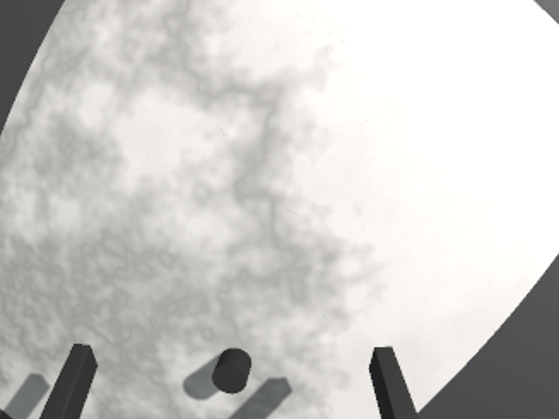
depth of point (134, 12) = 0.159m
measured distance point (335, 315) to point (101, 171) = 0.123m
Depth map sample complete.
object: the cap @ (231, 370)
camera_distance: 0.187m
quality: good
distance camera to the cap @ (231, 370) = 0.187m
